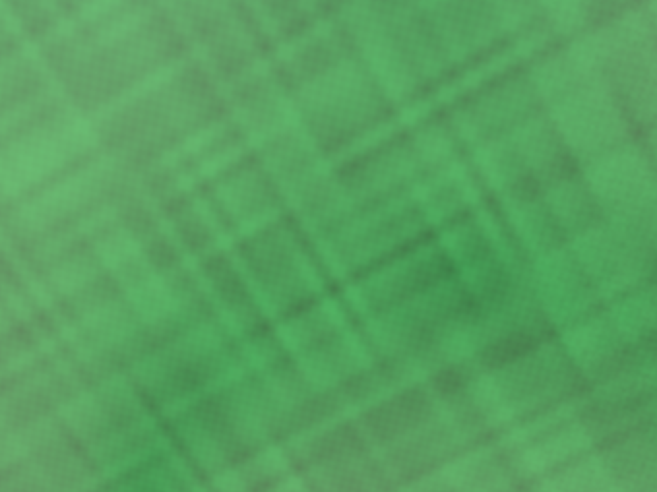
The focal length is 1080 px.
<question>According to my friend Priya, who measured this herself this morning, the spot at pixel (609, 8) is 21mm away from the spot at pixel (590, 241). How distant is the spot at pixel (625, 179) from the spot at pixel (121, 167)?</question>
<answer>47mm</answer>
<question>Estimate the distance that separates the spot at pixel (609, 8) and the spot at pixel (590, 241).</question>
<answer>21mm</answer>
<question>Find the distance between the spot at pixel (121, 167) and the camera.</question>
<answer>102mm</answer>
